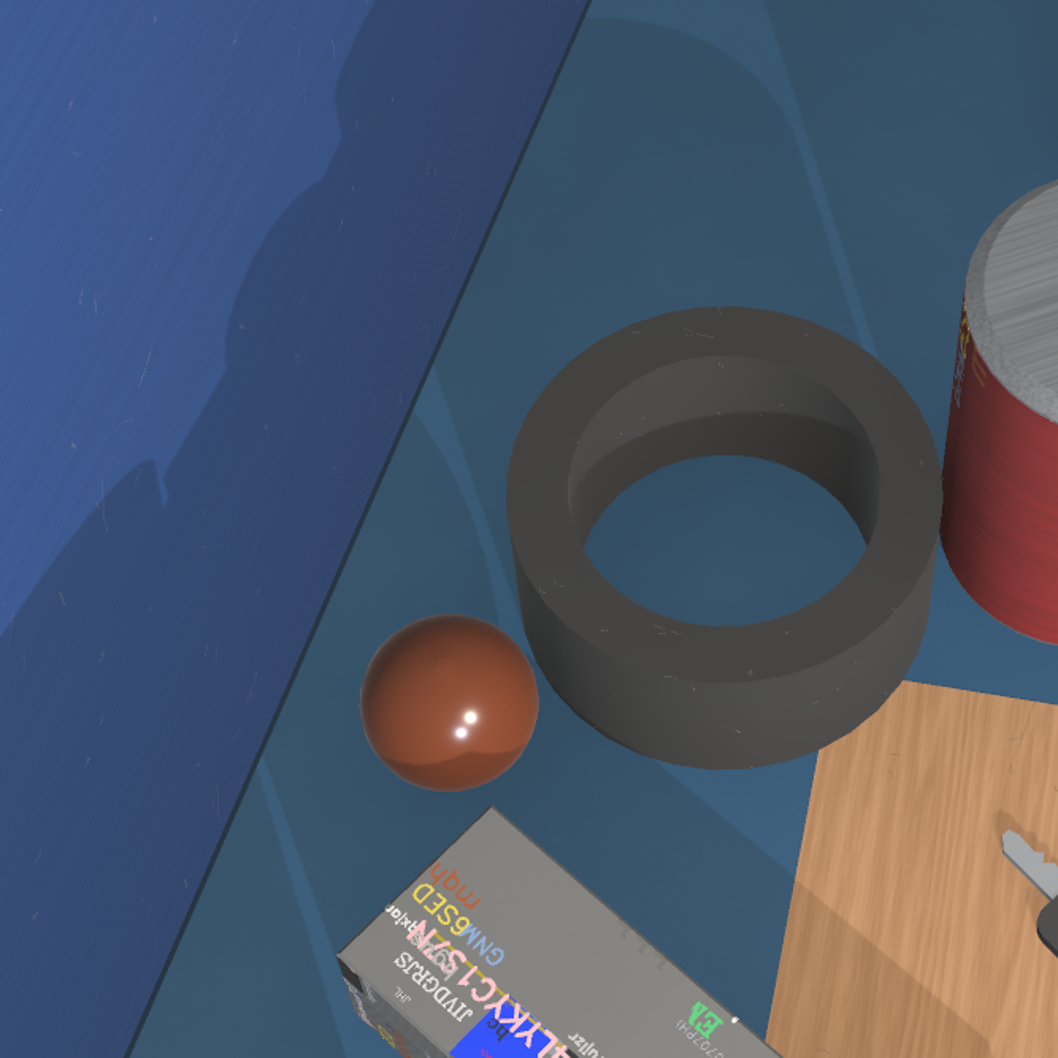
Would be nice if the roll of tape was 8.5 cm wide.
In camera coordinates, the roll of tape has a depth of 72.6 cm.
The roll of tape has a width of 10.2 cm.
